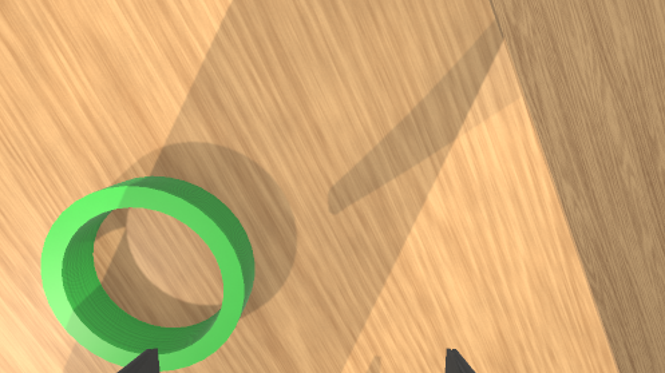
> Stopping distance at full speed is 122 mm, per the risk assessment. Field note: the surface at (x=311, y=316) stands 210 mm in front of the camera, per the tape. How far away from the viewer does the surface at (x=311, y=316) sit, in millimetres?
210 mm
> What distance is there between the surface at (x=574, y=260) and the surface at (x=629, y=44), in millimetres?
around 1118 mm
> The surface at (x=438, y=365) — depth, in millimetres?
around 215 mm
